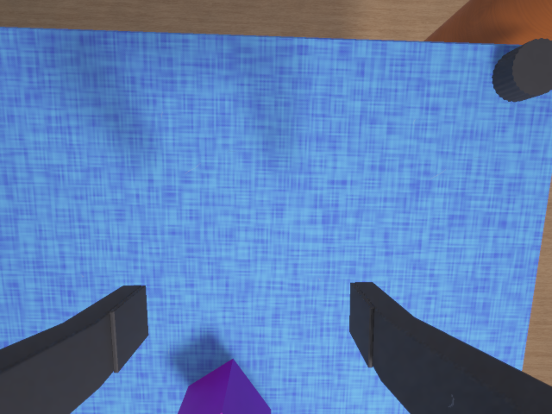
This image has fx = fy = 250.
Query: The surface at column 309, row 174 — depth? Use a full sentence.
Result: The surface at column 309, row 174 has a depth from the camera of 207 mm.
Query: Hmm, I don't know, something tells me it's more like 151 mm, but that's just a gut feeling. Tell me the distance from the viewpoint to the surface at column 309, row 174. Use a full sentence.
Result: The depth of the surface at column 309, row 174 is 207 mm.
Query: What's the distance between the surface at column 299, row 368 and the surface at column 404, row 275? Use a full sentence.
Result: A string stretched from the surface at column 299, row 368 to the surface at column 404, row 275 would measure 125 mm.
